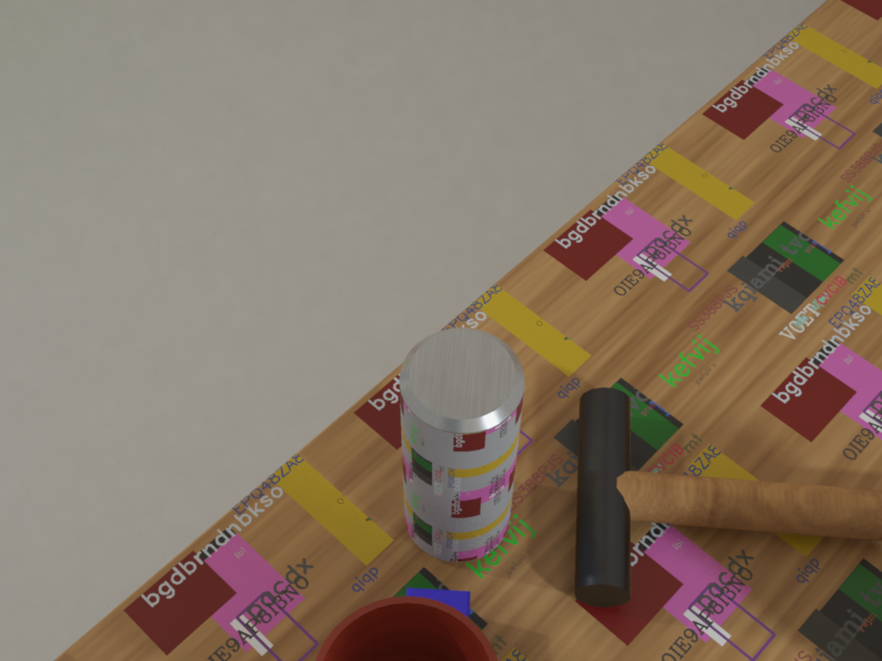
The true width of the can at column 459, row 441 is 51mm.
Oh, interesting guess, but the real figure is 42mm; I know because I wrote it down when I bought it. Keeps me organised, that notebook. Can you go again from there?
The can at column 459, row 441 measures 42mm across.
